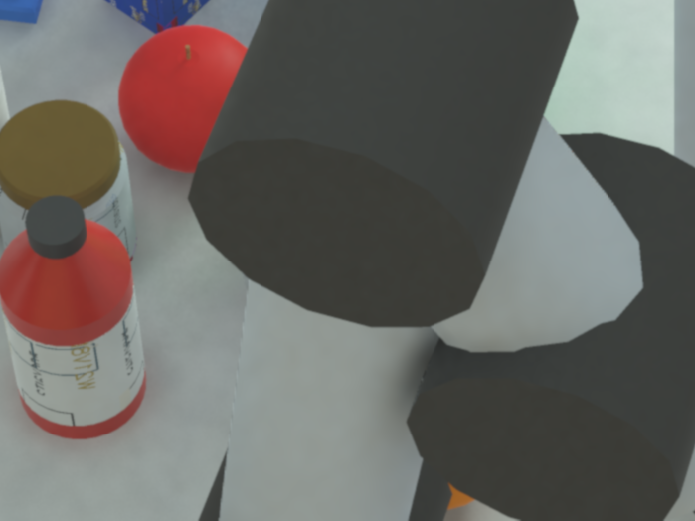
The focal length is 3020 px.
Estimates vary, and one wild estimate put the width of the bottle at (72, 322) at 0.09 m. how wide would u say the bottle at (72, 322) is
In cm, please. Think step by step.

Distance ≈ 156.0 cm
Endpoints: (6, 327), (136, 306)
Apparent size = √((136 − 6)² + (327 − 306)²) = 132 px
Physical size = distance × apparent size / focal length = 156.0 × 132 / 3020 = 6.8 cm
